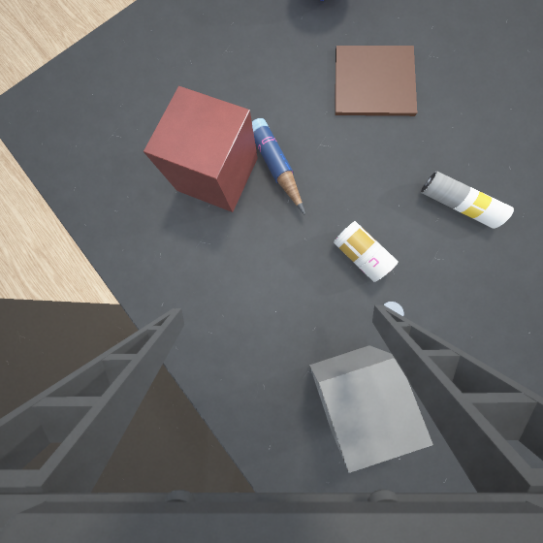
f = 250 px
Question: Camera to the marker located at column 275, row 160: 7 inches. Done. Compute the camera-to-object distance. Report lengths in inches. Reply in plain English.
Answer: The depth is 7 inches.

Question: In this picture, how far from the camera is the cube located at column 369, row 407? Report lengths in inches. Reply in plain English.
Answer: The depth is 4.8 inches.

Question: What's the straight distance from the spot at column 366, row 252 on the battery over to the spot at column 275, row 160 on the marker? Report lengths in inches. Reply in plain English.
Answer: It comes to 3.6 inches.

